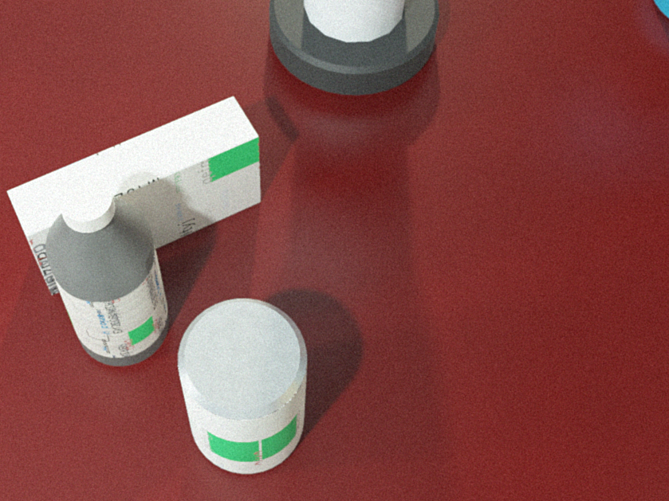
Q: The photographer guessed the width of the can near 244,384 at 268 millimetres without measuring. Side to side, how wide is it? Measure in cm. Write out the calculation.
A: Depth ≈ 59.0 cm
Endpoints: (182, 386), (304, 386)
Apparent size = 304 - 182 = 122 px
Focal length ≈ 1050 px
True size = depth · apparent size / focal length = 59.0 · 122 / 1050 = 6.9 cm
